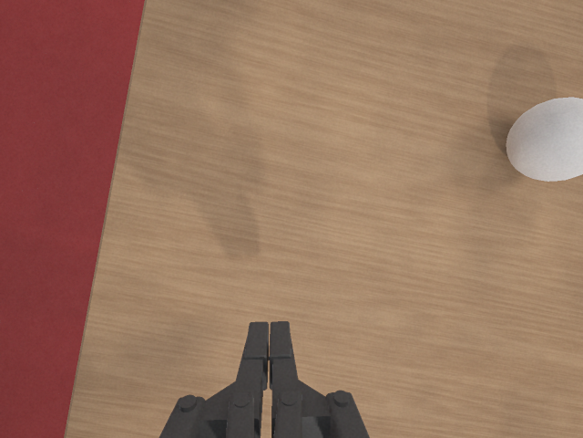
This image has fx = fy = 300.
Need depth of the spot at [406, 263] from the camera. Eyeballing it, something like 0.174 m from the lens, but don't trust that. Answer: 0.168 m
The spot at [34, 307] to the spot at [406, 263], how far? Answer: 1.291 m
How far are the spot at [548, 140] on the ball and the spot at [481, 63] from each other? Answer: 0.058 m
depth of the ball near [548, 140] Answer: 0.136 m
